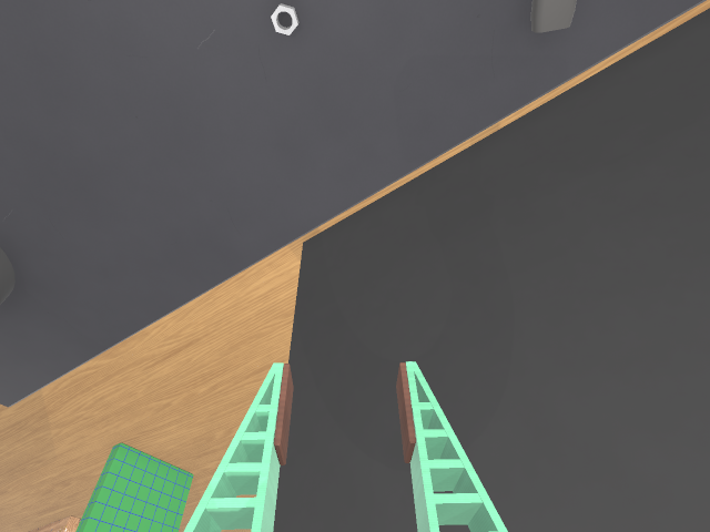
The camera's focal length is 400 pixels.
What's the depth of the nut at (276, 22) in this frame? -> Approximately 16.4cm.
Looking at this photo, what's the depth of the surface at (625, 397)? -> Approximately 40.5cm.
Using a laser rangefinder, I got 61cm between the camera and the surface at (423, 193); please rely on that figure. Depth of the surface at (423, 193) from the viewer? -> 61cm.
